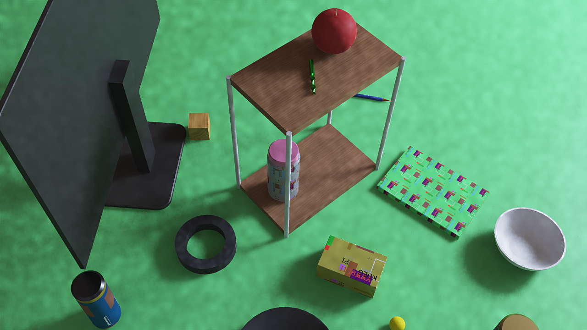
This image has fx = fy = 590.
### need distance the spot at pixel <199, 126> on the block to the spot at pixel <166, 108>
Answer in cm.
12.8

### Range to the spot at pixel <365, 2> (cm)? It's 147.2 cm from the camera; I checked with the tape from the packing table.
147.2

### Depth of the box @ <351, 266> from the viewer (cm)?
100.6

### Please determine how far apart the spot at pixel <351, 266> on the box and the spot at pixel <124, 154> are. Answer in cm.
50.4

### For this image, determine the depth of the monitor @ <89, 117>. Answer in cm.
87.8

